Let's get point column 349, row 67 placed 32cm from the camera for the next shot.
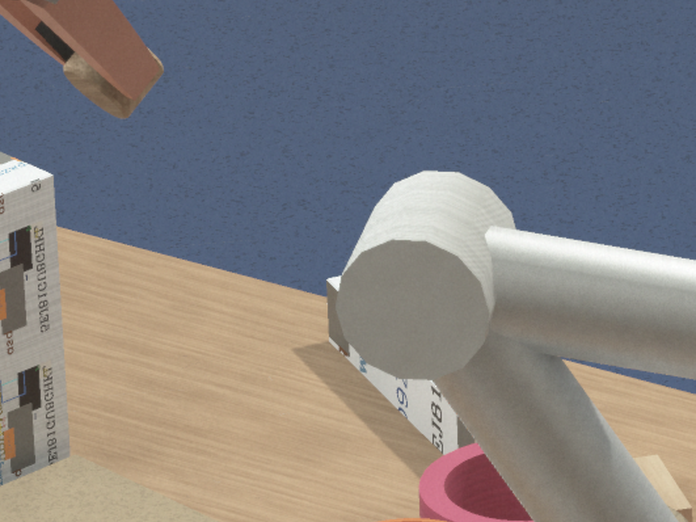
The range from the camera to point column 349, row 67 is 544cm.
